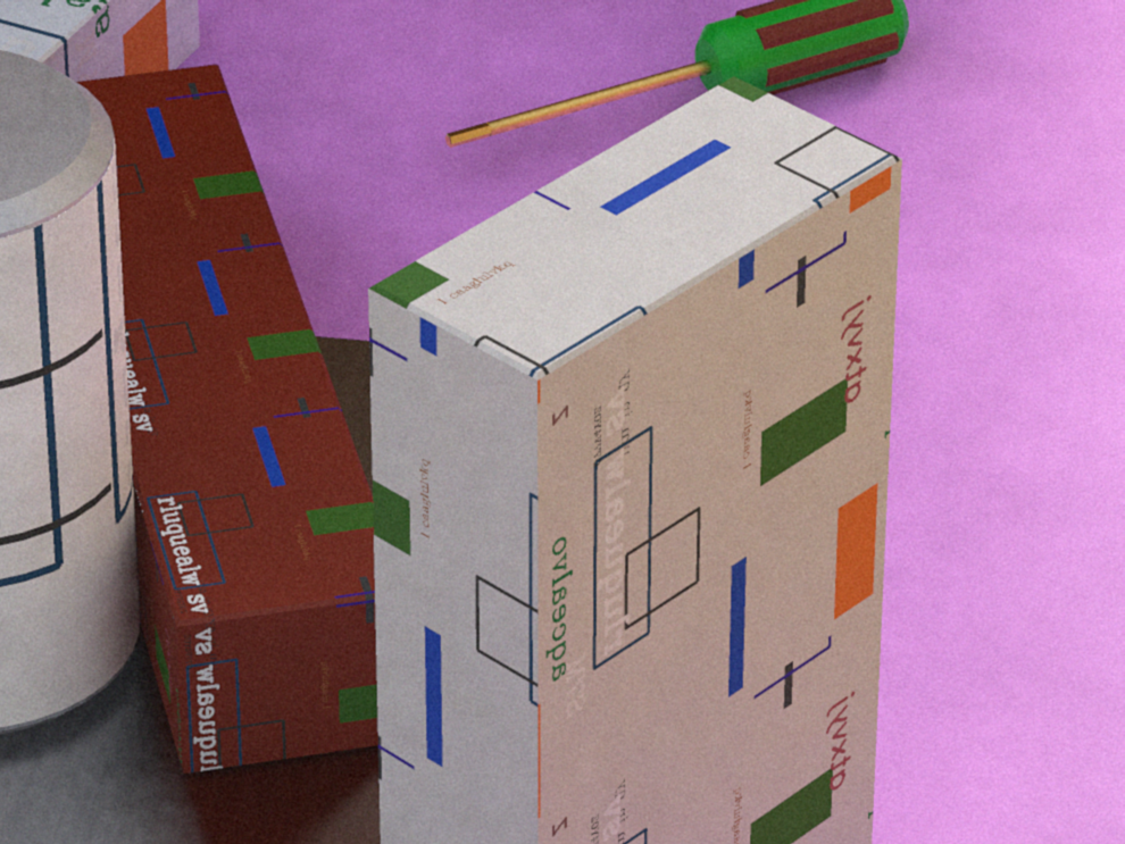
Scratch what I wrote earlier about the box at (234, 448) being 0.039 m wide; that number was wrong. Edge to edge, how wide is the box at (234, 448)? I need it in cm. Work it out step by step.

Depth: about 111.3 cm
Edges: (129, 427), (337, 402)
Size in pixels = sqrt((337 - 129)^2 + (427 - 402)^2) = 209 px
Focal length: about 5620 px
Physical size = depth * size in pixels / focal length = 111.3 * 209 / 5620 = 4.1 cm
